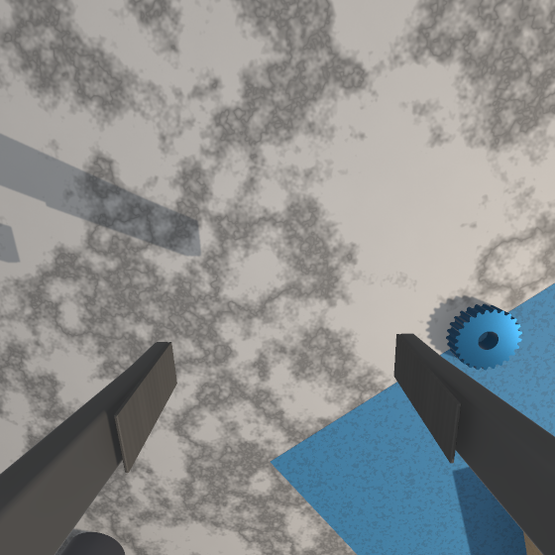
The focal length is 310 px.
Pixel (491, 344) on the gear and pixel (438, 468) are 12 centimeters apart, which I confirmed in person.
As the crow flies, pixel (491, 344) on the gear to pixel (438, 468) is 12 centimeters.
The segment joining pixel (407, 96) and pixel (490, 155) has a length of 6.6 centimeters.
